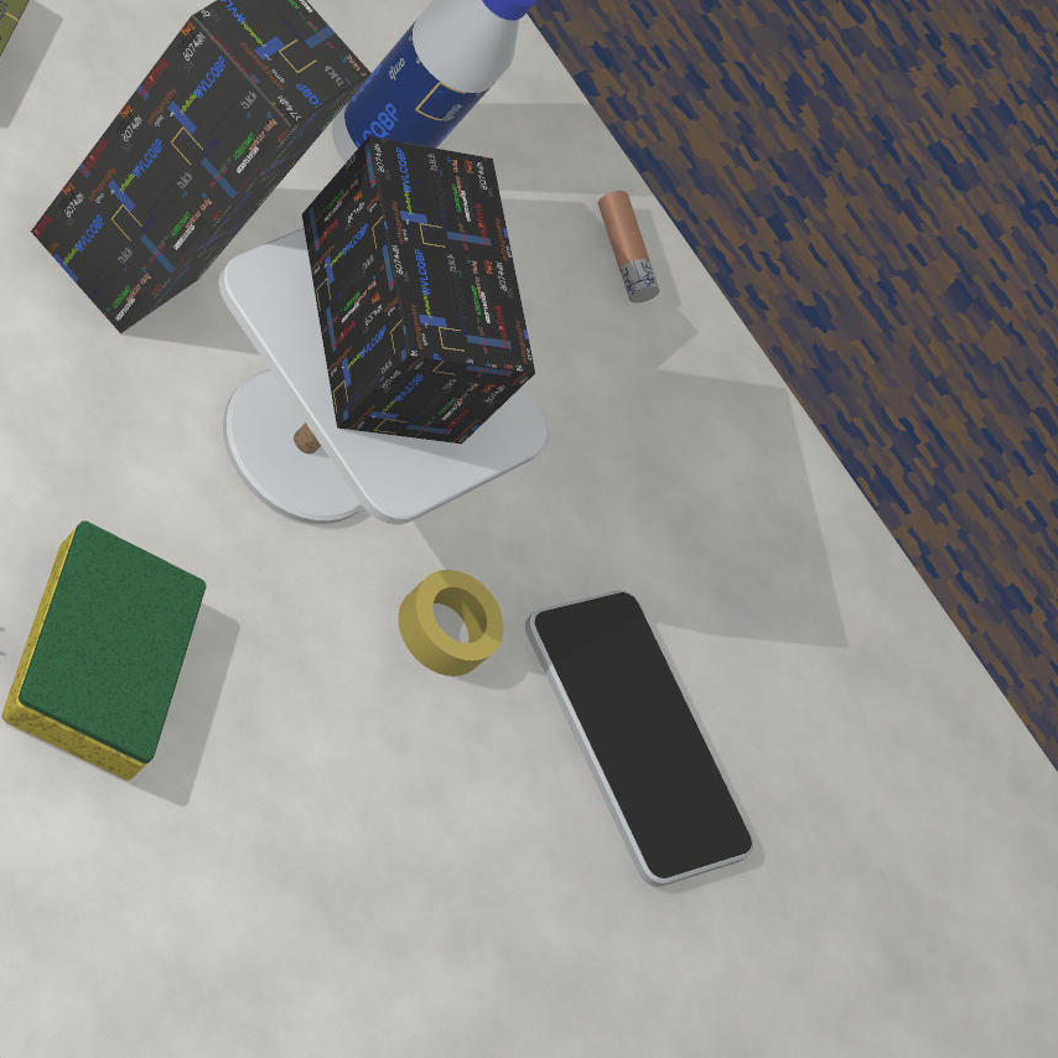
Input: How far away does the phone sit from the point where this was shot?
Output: 1.67 metres.
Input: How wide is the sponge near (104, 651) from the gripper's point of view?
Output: 0.07 metres.
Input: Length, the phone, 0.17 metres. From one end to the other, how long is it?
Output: 0.17 metres.
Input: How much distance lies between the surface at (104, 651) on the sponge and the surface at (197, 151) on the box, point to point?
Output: 0.27 metres.
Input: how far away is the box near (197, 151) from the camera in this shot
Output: 1.66 metres.
